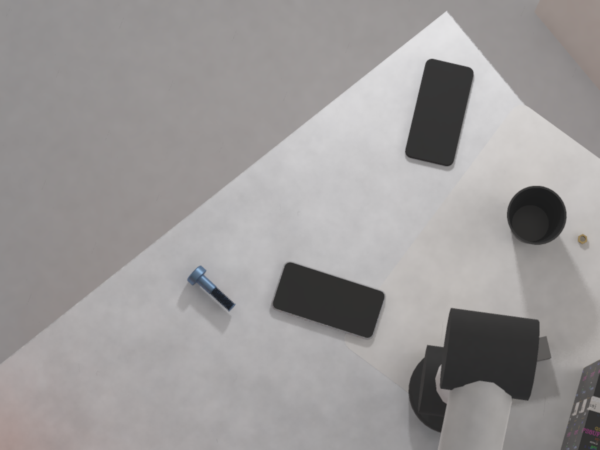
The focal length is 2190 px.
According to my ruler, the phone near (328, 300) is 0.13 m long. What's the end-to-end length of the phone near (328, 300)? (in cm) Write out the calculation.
Actual size = 13.0 cm (as stated)
So the length is 13.0 cm.
